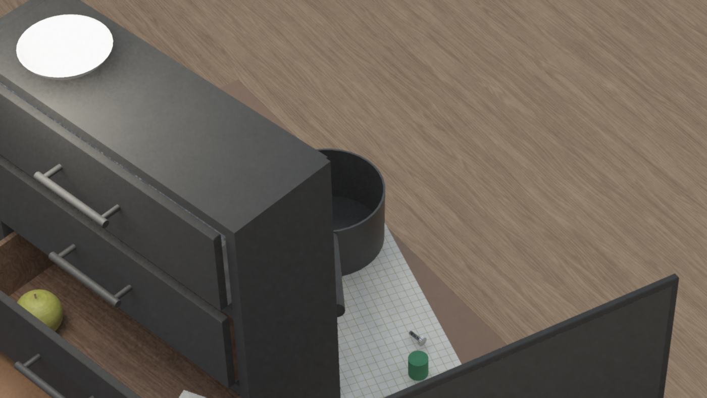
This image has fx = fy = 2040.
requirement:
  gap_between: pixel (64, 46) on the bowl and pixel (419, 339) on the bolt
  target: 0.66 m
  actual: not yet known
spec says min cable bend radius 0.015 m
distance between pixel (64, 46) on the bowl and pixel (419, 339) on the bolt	0.63 m.
